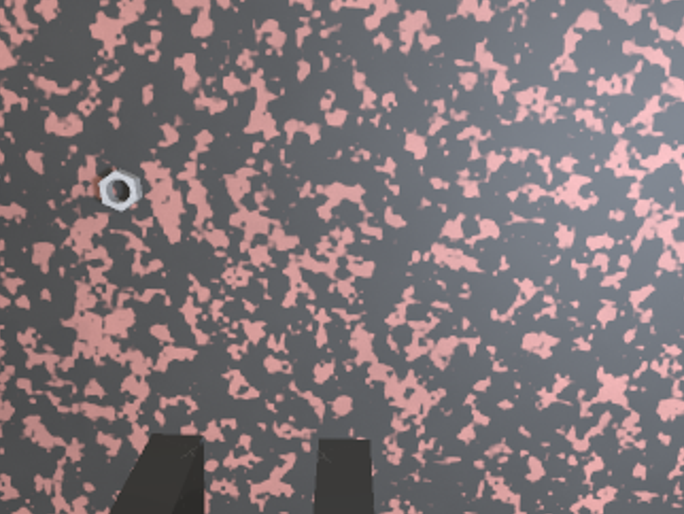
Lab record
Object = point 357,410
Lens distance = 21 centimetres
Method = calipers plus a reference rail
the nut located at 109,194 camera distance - 19.3 centimetres
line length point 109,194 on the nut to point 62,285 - 3.2 centimetres
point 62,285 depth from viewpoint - 20.2 centimetres
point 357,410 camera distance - 21 centimetres
